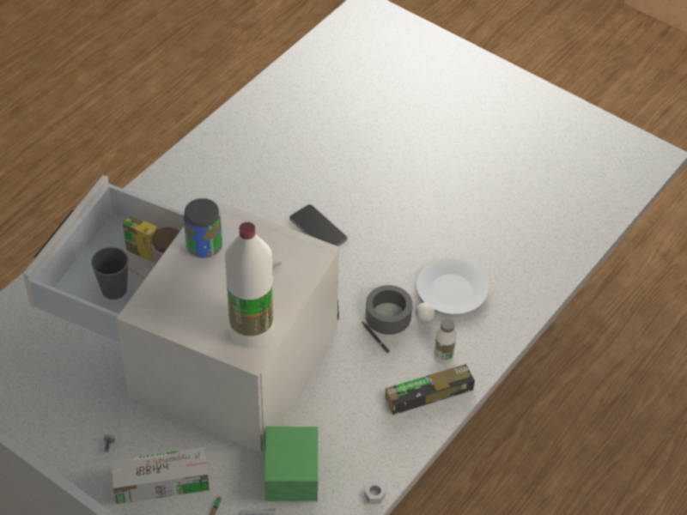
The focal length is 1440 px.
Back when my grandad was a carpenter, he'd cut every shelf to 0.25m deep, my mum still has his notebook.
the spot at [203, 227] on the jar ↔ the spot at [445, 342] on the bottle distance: 0.59m
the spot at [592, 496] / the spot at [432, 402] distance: 0.8m
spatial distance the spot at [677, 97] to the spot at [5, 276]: 2.19m
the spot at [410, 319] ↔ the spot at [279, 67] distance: 0.9m
